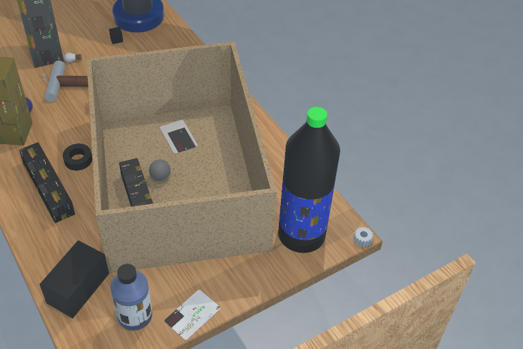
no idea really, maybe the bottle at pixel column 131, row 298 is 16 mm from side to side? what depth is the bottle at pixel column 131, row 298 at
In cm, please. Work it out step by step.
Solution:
Real span: about 5.9 cm
Edges: (113, 300), (149, 294)
Span in pixels = sqrt((149 - 113)^2 + (300 - 294)^2) = 36 px
Focal length: about 720 px
Depth = focal length * real span / span in pixels = 720 * 5.9 / 36 = 118.0 cm
